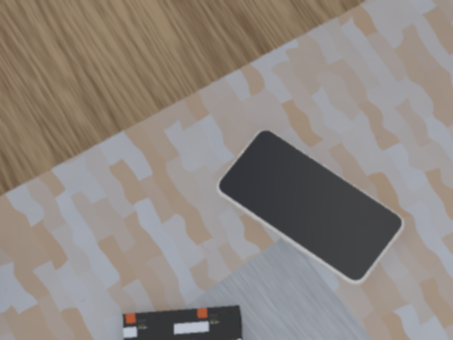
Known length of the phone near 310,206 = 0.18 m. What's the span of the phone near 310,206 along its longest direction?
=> 0.18 m
